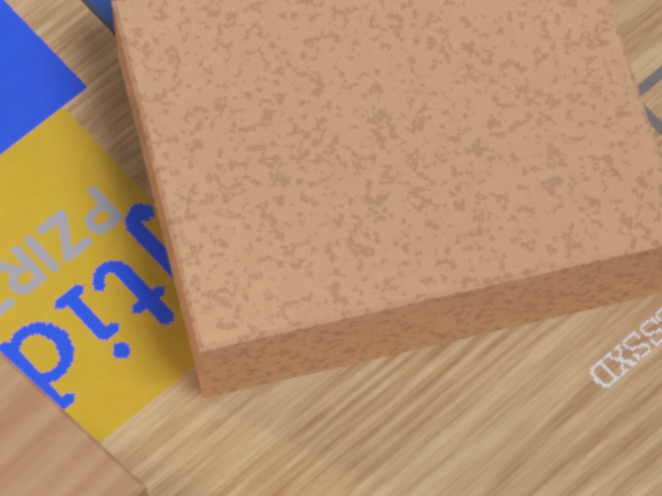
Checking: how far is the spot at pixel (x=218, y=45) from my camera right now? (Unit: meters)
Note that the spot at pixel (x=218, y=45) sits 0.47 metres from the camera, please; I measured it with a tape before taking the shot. 0.47
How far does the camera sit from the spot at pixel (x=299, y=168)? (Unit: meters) 0.461
